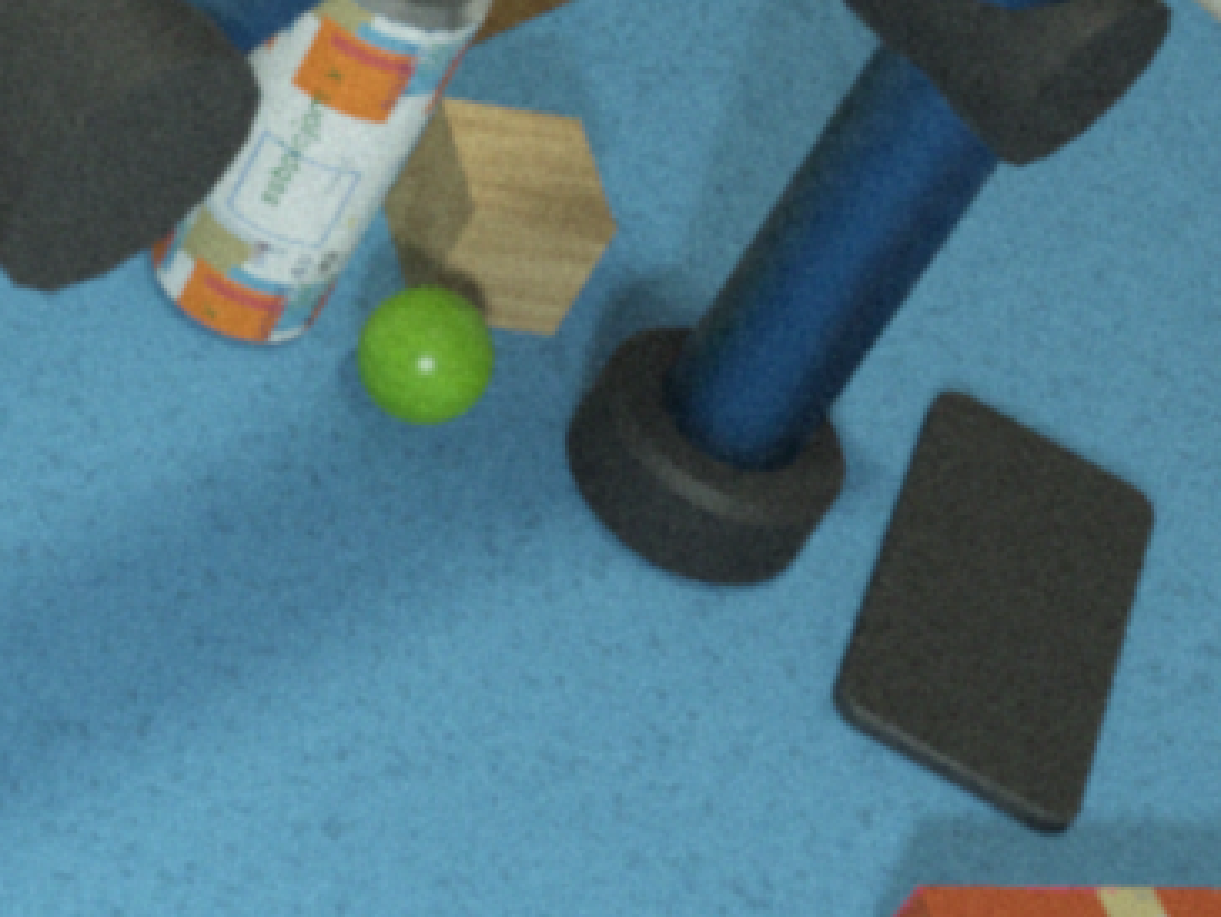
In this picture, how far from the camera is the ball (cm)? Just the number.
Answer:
116.8
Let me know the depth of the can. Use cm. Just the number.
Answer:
113.9
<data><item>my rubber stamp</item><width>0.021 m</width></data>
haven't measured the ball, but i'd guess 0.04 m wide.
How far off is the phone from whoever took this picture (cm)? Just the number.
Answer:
121
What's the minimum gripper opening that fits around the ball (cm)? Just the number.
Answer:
3.9
